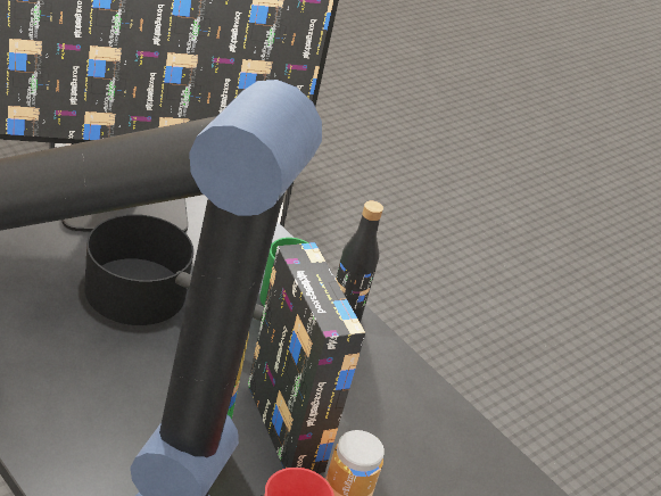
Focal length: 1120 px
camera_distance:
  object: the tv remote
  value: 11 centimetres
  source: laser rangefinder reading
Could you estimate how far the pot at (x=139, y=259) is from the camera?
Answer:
190 centimetres
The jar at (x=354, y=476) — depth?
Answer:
148 centimetres
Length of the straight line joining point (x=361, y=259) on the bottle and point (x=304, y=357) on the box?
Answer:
33 centimetres
